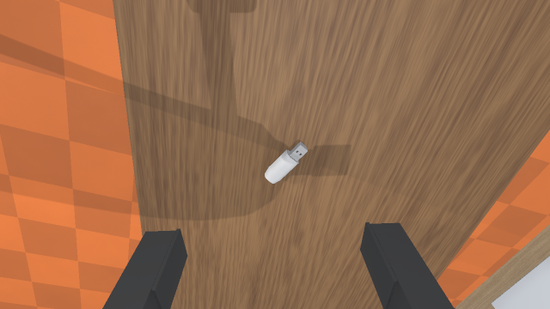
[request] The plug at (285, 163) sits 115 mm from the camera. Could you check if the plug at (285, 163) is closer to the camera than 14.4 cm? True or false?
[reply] True
